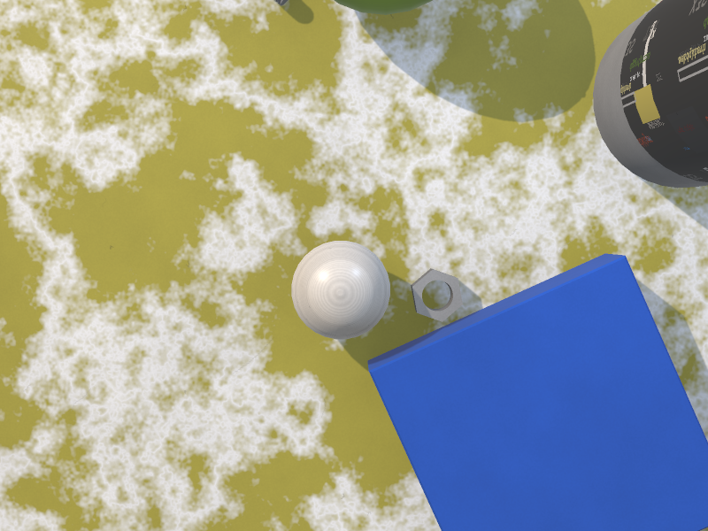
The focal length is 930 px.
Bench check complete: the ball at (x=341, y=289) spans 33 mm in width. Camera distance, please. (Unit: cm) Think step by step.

Real span = 3.3 cm (your figure)
Edges: (291, 289), (389, 289)
Span in pixels = 389 − 291 = 98 px
Depth = focal length × real span / span in pixels = 930 × 3.3 / 98 = 31.3 cm
